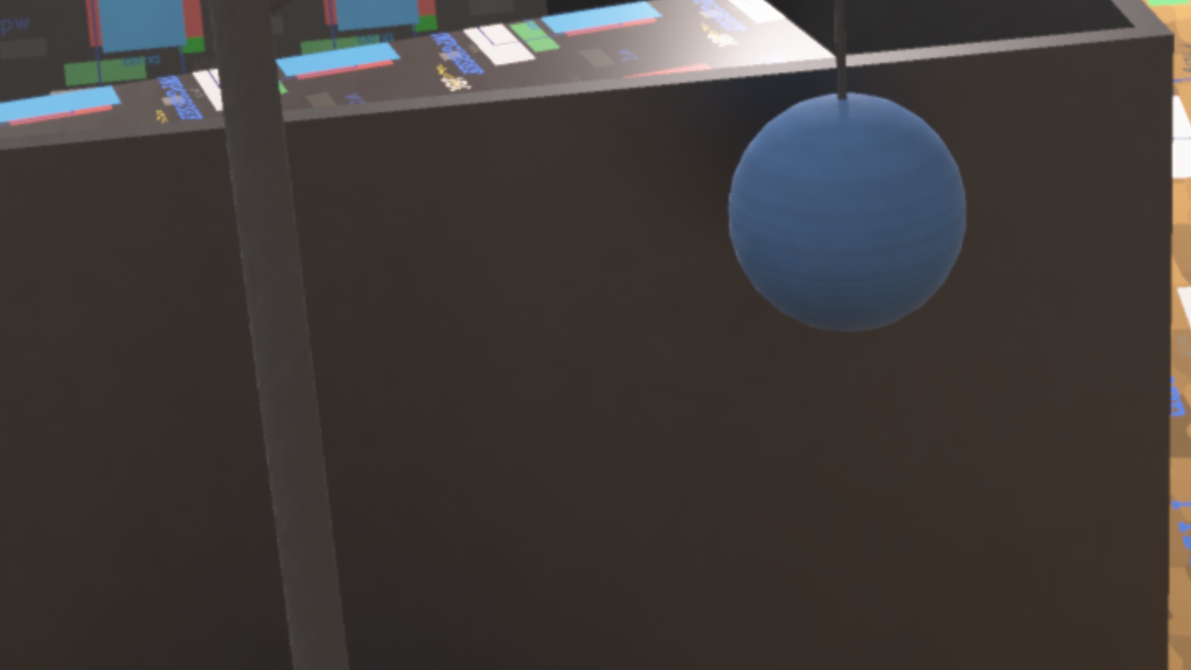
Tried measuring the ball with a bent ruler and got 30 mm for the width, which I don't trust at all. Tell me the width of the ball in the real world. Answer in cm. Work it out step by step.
Depth ~ 52.8 cm
Edge pixels: (729, 212), (964, 212)
Size in the image = 964 - 729 = 235 px
Focal length ~ 2990 px
Real size = depth * size in the image / focal length = 52.8 * 235 / 2990 = 4.1 cm
